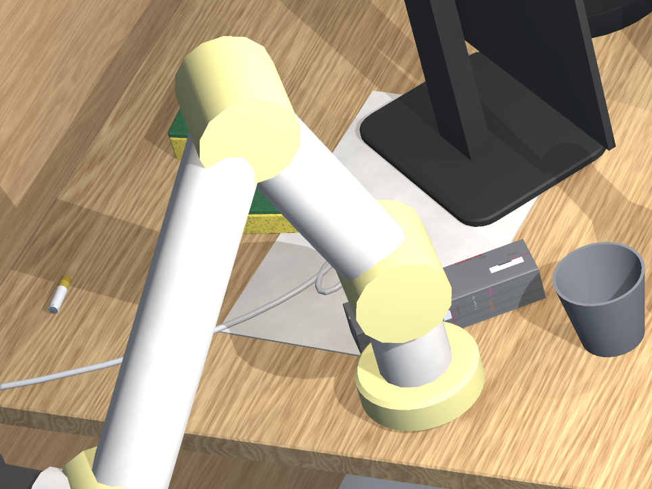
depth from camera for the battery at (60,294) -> 12 ft or so.
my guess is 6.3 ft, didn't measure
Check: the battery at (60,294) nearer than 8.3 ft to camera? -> No.
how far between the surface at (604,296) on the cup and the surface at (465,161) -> My estimate is 0.9 ft.
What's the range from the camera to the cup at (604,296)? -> Maybe 11.3 ft.
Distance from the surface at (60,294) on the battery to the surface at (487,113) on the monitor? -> About 1.5 ft.
